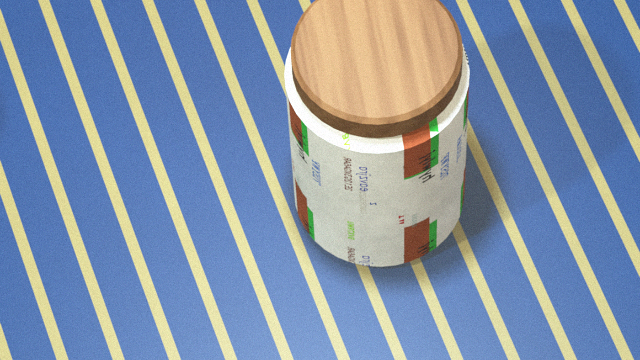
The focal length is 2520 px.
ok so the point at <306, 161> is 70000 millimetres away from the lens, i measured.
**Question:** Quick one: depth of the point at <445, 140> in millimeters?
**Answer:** 1047 millimetres.

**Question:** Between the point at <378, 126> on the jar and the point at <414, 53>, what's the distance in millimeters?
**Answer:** 36 millimetres.

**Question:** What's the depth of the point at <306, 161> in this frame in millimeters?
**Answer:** I think there's been a mix-up: it looks like 1068 millimetres, not 70000 millimetres.

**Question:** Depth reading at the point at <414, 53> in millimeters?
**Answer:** 1030 millimetres.

